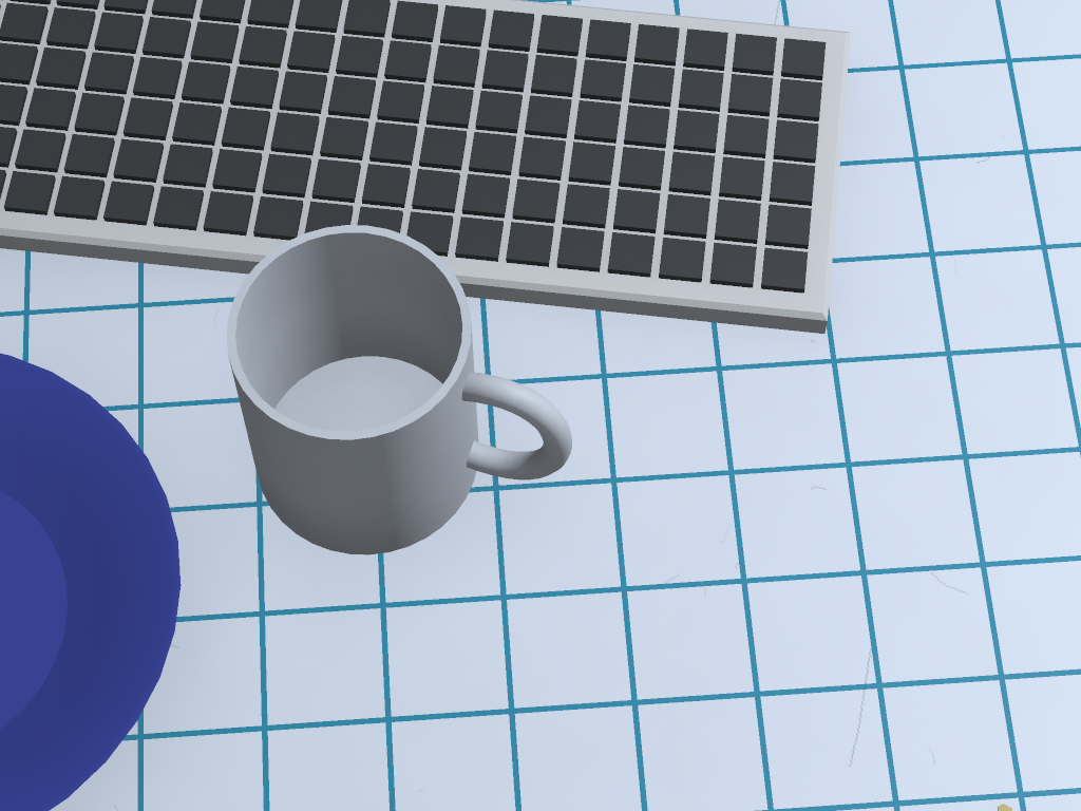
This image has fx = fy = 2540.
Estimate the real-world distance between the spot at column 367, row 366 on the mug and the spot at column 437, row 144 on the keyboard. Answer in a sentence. A string stretched from the spot at column 367, row 366 on the mug to the spot at column 437, row 144 on the keyboard would measure 0.093 m.
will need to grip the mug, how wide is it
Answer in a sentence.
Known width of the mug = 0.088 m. In reality, the mug is 0.088 m wide.
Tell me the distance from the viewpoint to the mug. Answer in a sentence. The camera sees the mug at a depth of 0.94 m.
